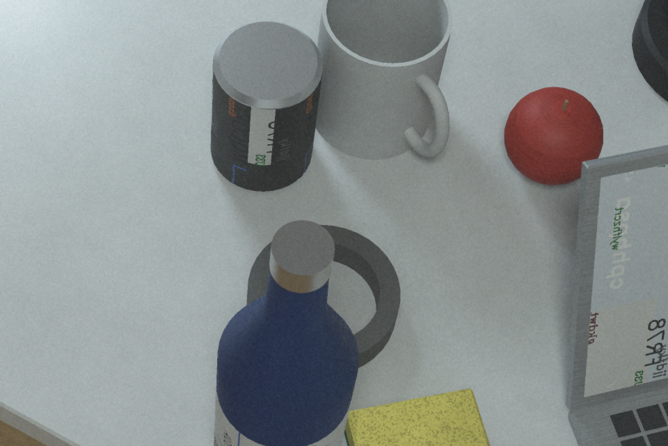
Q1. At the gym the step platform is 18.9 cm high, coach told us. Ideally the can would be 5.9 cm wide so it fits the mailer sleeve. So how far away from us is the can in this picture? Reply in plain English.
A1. Its depth is about 97.3 cm.

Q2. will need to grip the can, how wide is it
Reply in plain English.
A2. 7.2 cm

